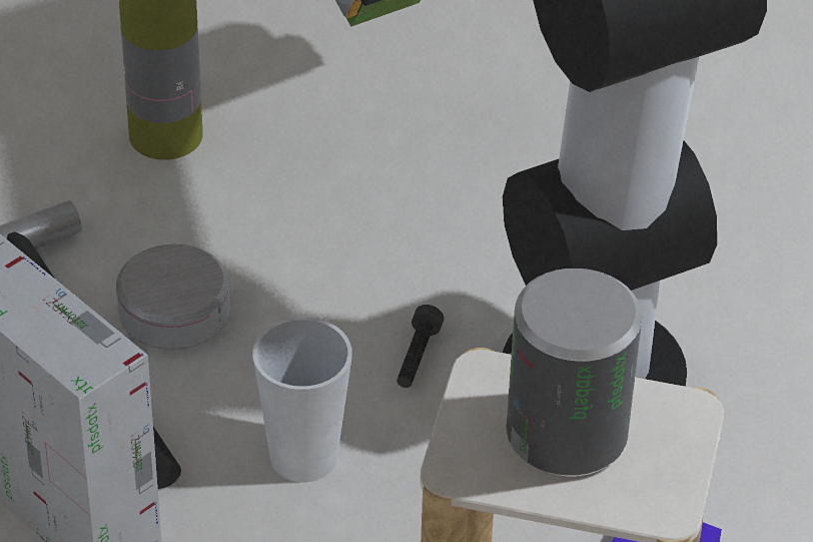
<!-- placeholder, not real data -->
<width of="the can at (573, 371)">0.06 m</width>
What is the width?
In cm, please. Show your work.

Depth ≈ 160.3 cm
Endpoints: (511, 367), (634, 376)
Apparent span = √((634 − 511)² + (376 − 367)²) = 123 px
Focal length ≈ 2750 px
Real span = depth × apparent span / focal length = 160.3 × 123 / 2750 = 7.2 cm
